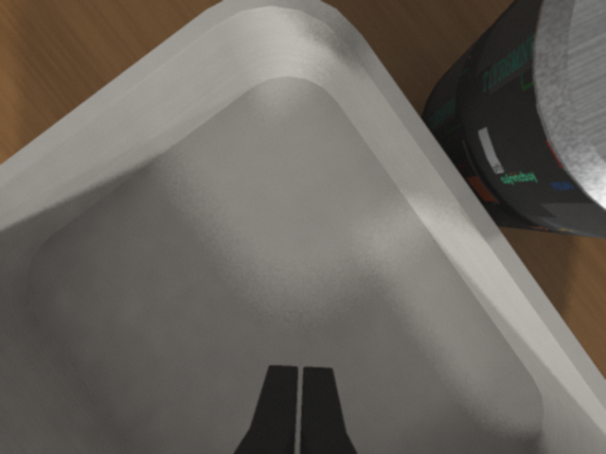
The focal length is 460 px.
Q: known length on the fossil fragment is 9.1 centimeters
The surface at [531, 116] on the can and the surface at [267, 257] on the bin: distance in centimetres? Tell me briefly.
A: ~12.5 centimeters
